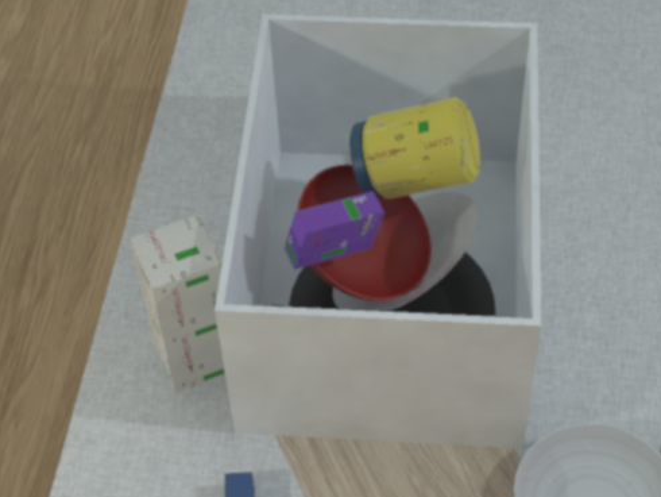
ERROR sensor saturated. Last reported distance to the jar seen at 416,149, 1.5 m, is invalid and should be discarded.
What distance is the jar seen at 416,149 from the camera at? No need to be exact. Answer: 1.4 m.
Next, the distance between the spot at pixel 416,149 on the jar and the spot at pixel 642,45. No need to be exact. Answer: 0.5 m.
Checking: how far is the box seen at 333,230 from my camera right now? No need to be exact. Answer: 1.4 m.
